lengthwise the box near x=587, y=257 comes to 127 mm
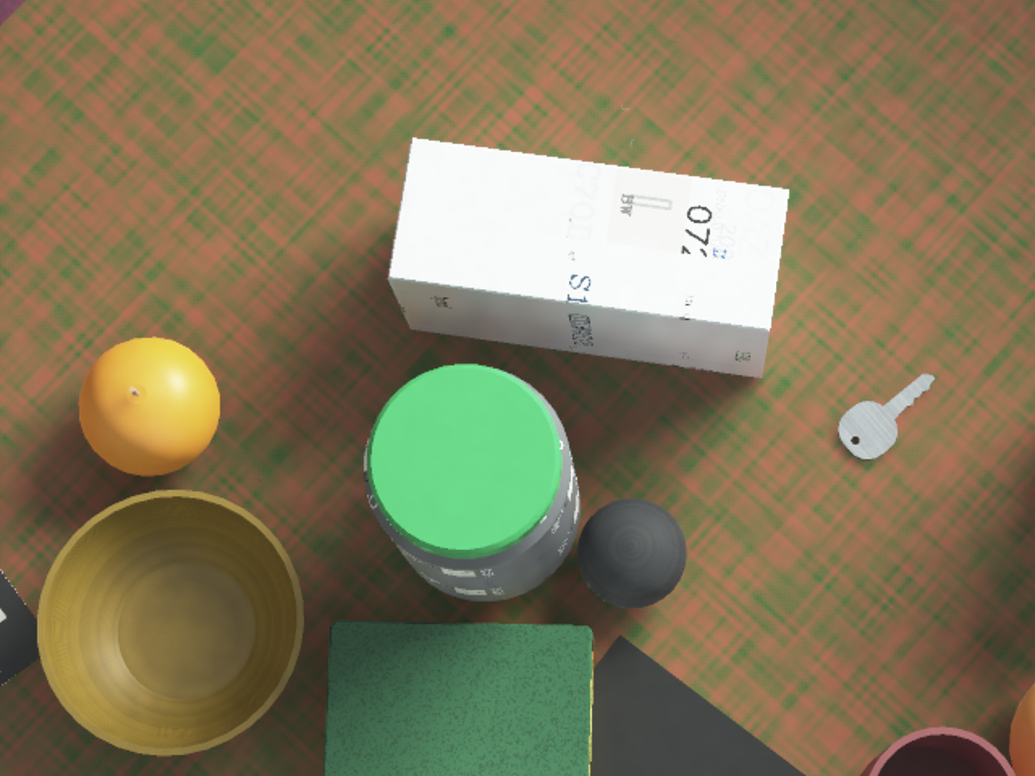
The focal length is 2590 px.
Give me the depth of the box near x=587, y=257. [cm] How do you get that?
Real size = 12.7 cm (given)
Edges: (397, 231), (775, 283)
Size in the image = √((775 - 397)² + (283 - 231)²) = 382 px
Depth = focal length · real size / size in the image = 2590 · 12.7 / 382 = 86.1 cm
